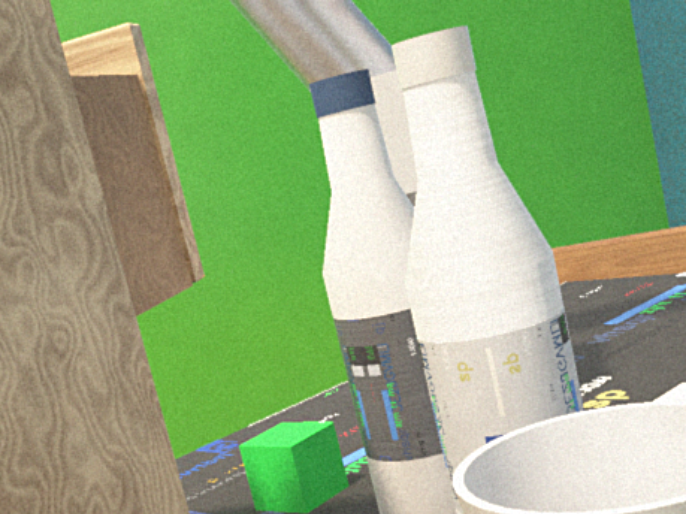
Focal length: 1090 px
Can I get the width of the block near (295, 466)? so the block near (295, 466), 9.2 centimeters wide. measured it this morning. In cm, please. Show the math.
Real size = 9.2 cm (as stated)
So the width is 9.2 cm.
